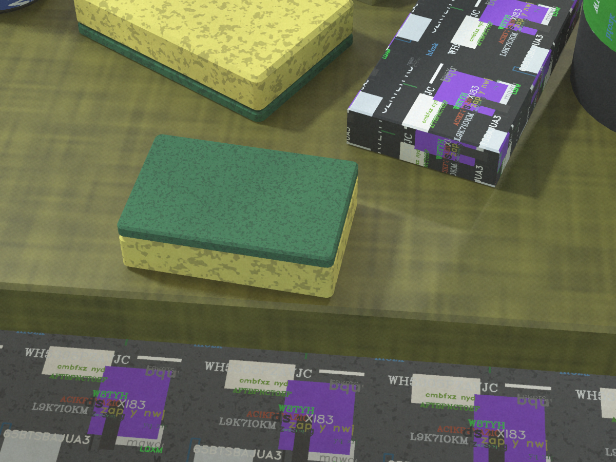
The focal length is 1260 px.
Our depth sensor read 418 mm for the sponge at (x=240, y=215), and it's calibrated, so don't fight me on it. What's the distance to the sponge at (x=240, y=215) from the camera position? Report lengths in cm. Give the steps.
Distance = 41.8 cm, as given
Answer: 41.8 cm
